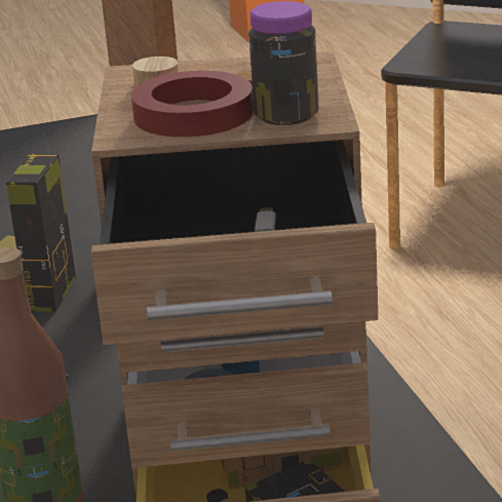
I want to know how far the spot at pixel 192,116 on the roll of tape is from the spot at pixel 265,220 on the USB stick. 118 millimeters.
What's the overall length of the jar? 113 millimeters.
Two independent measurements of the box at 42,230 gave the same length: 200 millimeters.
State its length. 200 millimeters.
